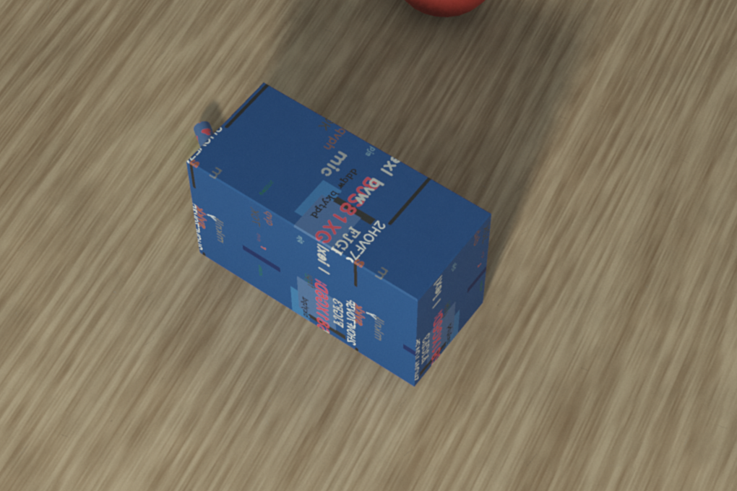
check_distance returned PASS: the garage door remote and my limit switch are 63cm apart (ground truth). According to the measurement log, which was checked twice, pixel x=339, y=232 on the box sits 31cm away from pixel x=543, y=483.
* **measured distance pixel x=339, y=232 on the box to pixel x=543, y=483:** 31cm
